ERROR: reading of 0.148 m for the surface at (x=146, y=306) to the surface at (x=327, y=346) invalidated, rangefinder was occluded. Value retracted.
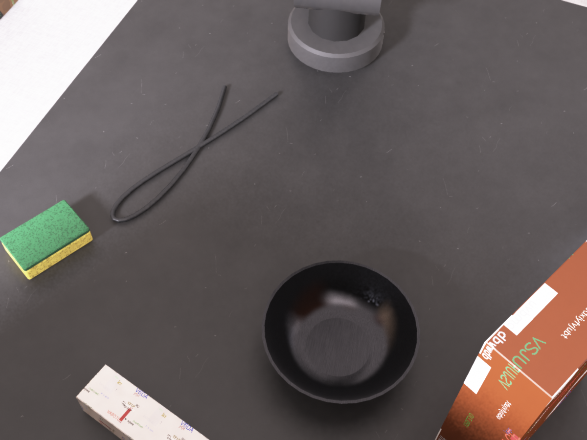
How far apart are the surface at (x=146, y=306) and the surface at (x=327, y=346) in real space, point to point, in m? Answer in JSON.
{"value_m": 0.207}

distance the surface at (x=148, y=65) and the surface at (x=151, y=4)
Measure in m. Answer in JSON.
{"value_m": 0.128}

